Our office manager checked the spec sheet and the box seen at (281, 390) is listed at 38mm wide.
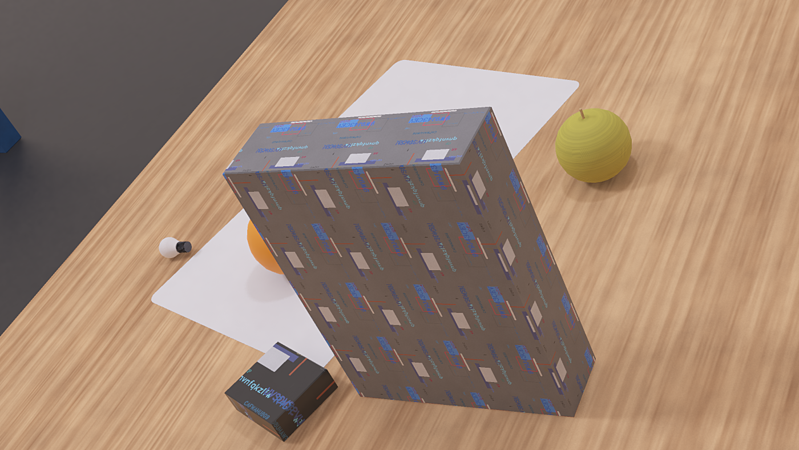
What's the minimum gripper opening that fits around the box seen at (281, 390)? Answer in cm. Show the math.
True size ≈ 3.8 cm (your figure)
No estimate is needed, so the answer is 3.8 cm.
